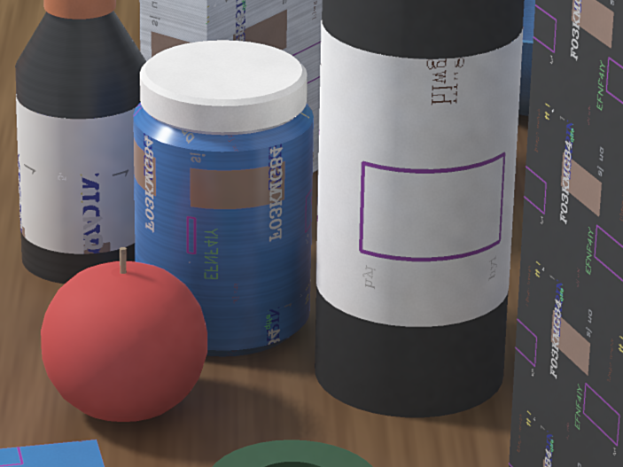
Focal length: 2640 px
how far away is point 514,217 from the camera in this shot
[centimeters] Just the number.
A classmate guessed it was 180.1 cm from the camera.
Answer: 119.5
